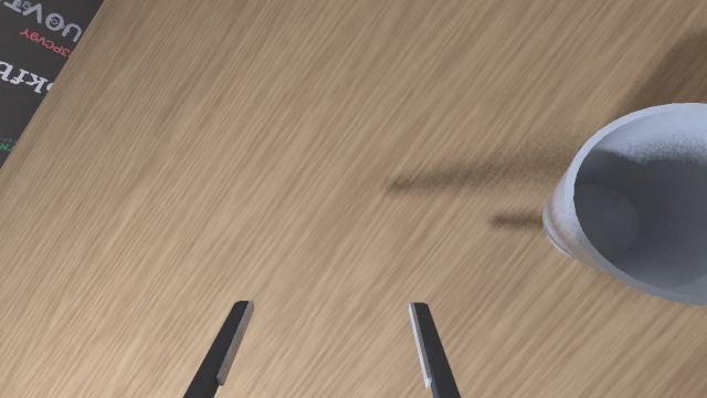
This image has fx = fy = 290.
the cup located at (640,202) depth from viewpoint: 0.169 meters.
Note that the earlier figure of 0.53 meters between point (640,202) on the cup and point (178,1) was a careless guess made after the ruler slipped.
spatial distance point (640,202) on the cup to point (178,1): 0.497 meters.
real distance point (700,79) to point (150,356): 0.48 meters.
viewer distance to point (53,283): 0.359 meters.
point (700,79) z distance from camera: 0.176 meters.
